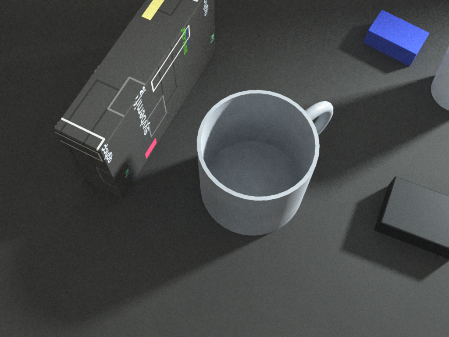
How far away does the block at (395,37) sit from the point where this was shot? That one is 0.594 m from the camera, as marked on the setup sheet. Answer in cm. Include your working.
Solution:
Distance from the camera ≈ 59.4 cm, as given
No estimate is needed, so the answer is 59.4 cm.
